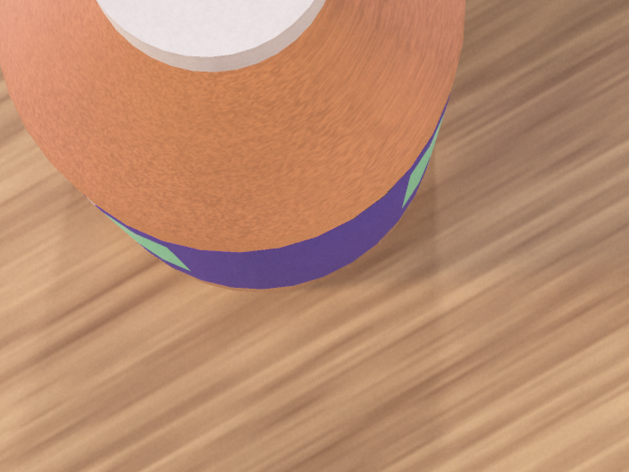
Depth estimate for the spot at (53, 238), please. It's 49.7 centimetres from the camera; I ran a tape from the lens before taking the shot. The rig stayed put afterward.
49.7 centimetres
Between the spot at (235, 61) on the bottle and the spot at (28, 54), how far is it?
About 5.3 centimetres
